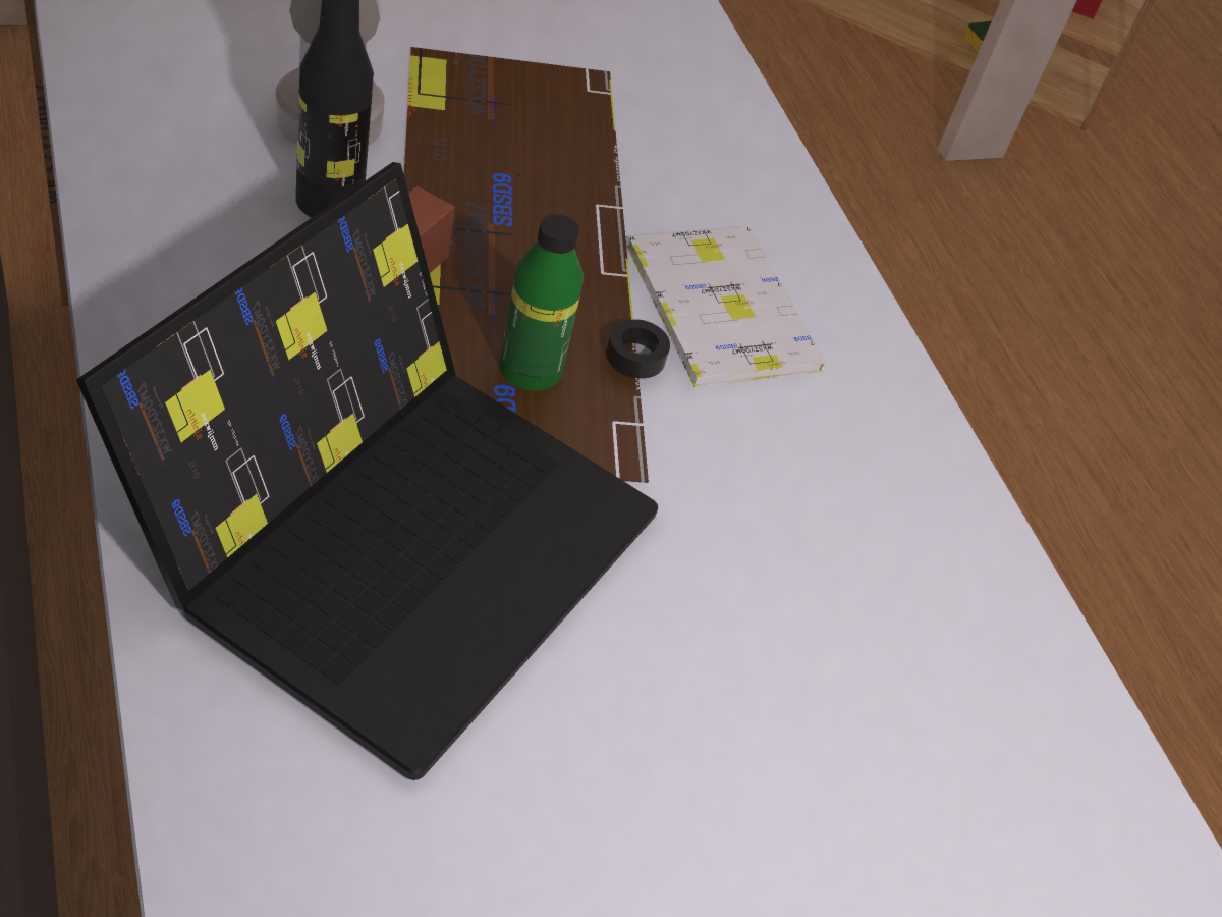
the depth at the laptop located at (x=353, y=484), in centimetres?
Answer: 110.5 cm
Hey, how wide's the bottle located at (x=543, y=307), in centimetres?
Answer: 5.2 cm
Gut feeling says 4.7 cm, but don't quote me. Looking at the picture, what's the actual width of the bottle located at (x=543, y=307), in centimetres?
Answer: 5.2 cm
